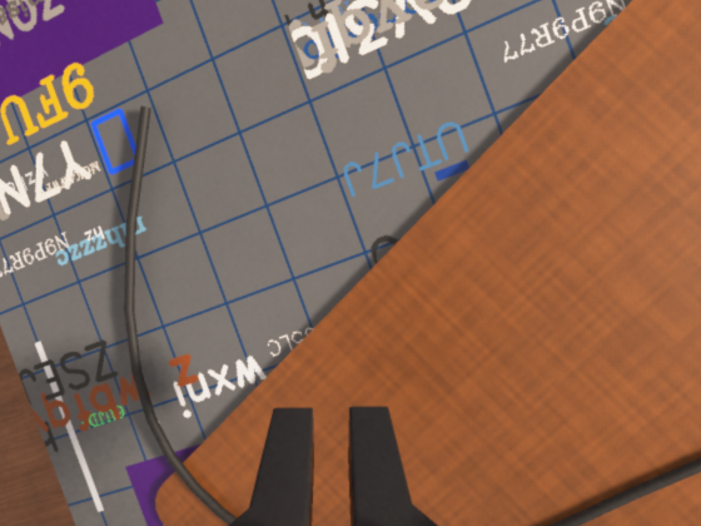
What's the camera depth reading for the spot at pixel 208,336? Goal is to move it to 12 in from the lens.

6.9 in

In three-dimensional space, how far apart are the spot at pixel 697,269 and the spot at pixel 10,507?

57.1 in

